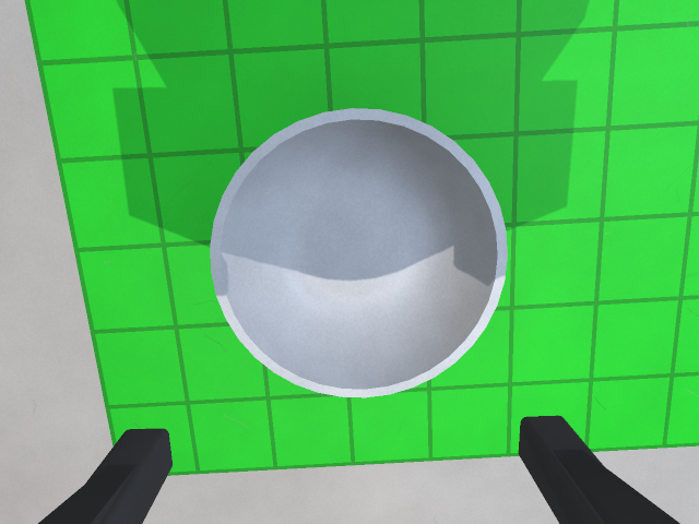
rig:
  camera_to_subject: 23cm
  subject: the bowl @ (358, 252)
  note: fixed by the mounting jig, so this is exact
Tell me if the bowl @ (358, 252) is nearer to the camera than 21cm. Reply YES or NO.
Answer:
NO
